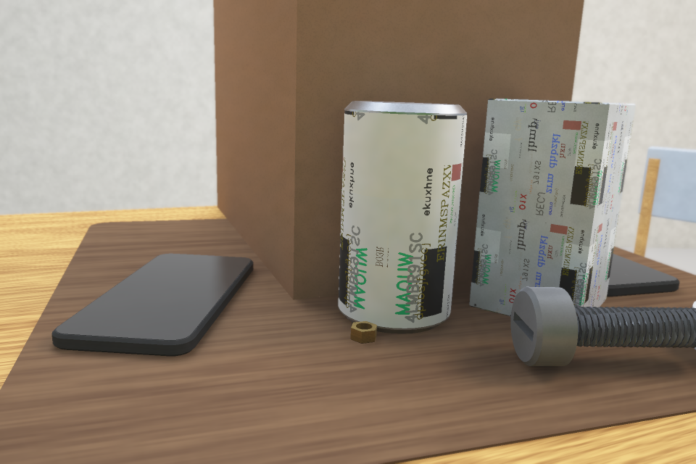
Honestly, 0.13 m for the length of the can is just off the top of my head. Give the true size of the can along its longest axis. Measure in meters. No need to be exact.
About 0.12 m.
